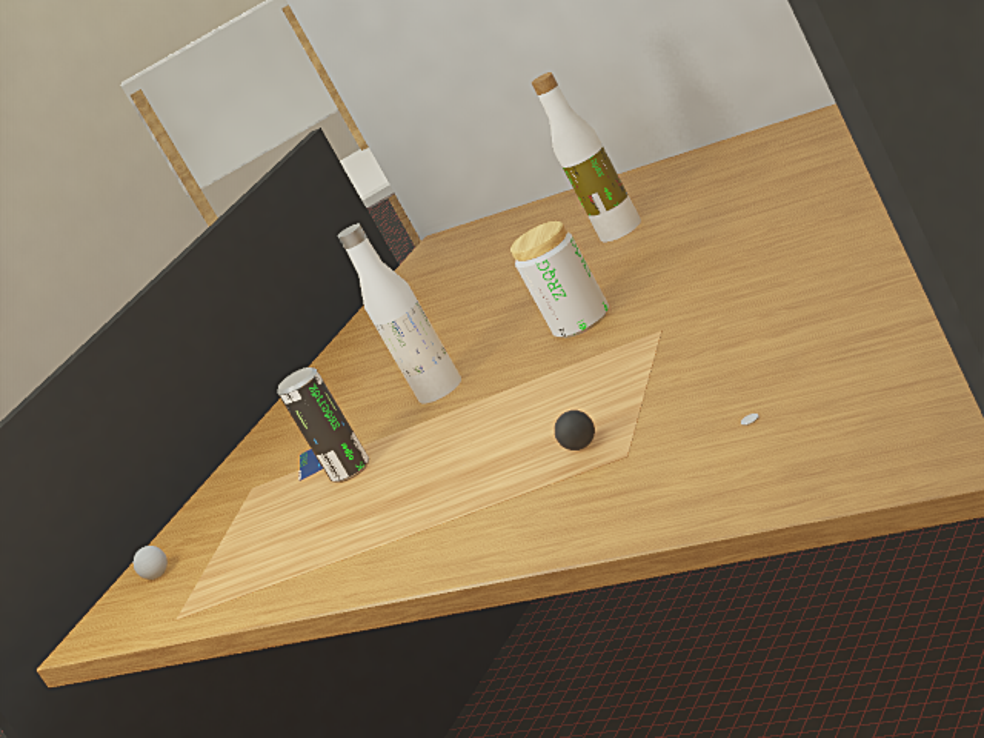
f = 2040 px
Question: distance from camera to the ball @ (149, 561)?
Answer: Roughly 239 cm.

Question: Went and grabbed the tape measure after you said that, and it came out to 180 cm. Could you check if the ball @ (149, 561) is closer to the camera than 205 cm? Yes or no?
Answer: yes

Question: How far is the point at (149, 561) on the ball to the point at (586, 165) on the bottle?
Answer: Straight line: 57 cm.

